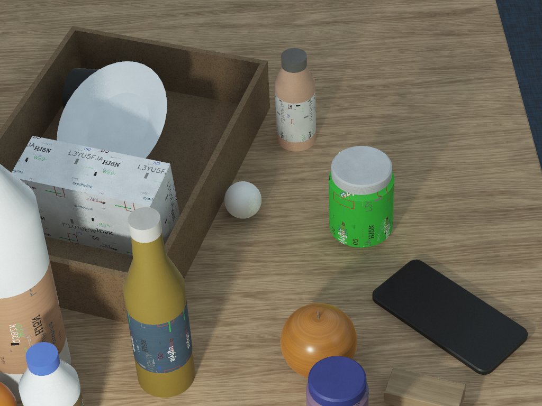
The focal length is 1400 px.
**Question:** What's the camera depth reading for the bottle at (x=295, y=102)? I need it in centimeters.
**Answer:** around 164cm

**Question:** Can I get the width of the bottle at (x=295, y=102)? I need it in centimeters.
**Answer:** around 5cm

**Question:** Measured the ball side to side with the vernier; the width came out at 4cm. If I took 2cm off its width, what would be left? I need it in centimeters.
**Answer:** 2cm

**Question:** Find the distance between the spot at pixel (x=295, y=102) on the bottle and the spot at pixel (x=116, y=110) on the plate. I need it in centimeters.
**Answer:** around 20cm

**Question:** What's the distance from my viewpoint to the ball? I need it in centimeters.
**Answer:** around 153cm

